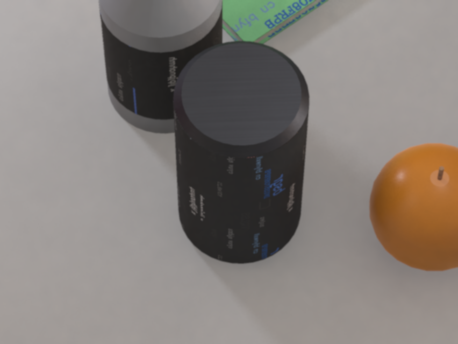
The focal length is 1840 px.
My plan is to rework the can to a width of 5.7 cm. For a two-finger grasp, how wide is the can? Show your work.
Distance ≈ 91.4 cm
Edge pixels: (176, 152), (305, 152)
Apparent span = 305 - 176 = 129 px
Real span = distance · apparent span / focal length = 91.4 · 129 / 1840 = 6.4 cm
